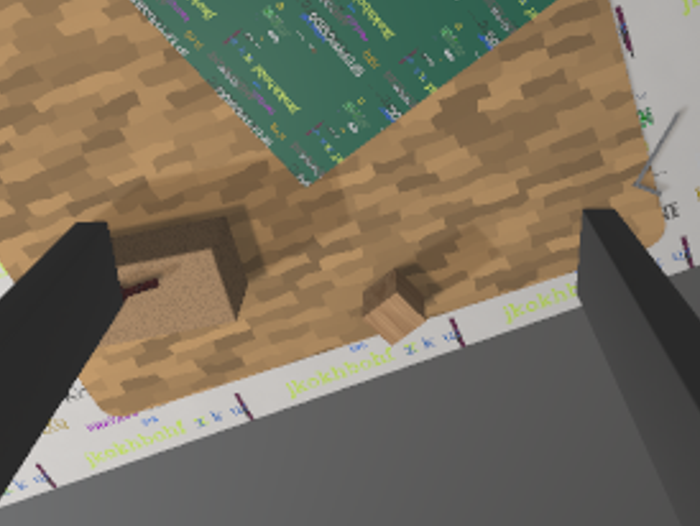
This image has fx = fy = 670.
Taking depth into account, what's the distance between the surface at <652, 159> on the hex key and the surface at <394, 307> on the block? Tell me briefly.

Just about 202 mm.

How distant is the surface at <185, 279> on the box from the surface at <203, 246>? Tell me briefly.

roughly 25 mm

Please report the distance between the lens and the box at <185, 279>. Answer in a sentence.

It's about 446 mm away.

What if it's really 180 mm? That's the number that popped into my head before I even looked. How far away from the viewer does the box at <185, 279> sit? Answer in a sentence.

It's 446 mm away.

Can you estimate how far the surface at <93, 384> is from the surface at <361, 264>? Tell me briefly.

approx 231 mm

